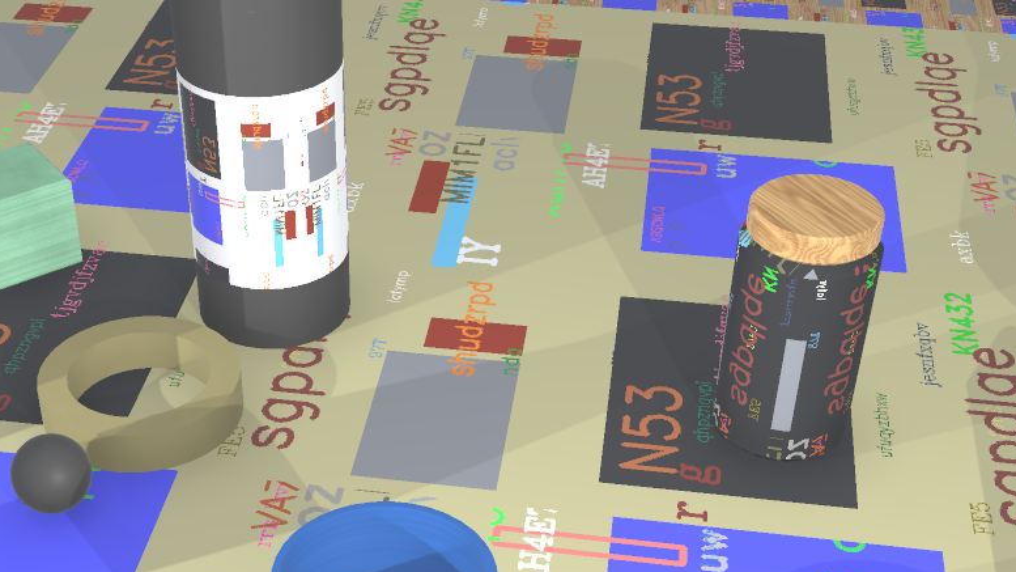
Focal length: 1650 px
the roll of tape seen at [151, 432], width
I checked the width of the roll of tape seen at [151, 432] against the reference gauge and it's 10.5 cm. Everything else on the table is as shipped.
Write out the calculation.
True span = 10.5 cm, as given
Answer: 10.5 cm
